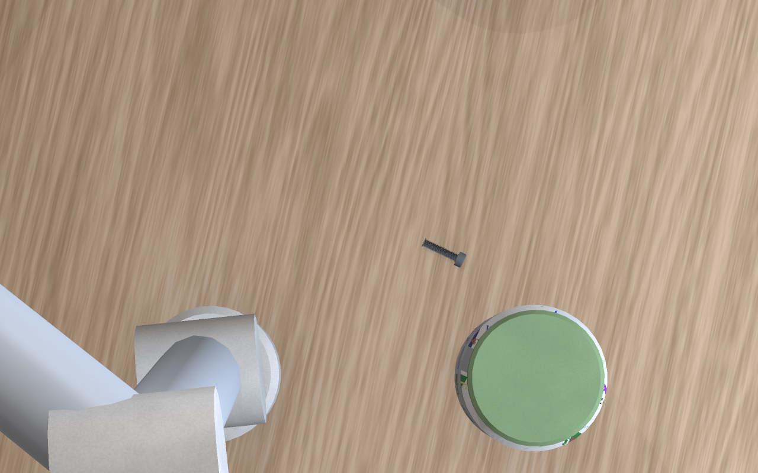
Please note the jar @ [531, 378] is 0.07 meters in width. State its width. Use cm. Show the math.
Actual size ≈ 7.0 cm (given)
Answer: 7.0 cm
